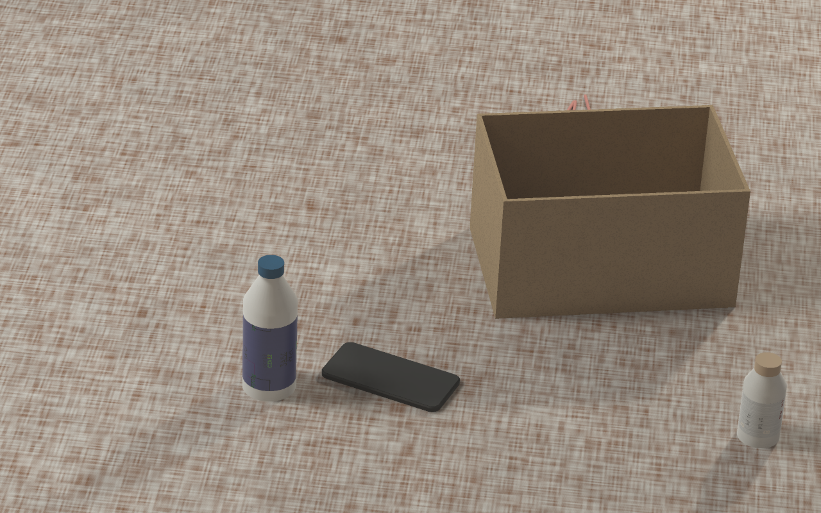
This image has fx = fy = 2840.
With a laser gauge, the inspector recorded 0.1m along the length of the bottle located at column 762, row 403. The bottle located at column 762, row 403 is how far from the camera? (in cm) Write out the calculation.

Actual span ≈ 10.0 cm (given)
Endpoints: (756, 447), (769, 352)
Span in pixels = √((769 − 756)² + (447 − 352)²) = 96 px
Depth = focal length × actual span / span in pixels = 2840 × 10.0 / 96 = 295.8 cm
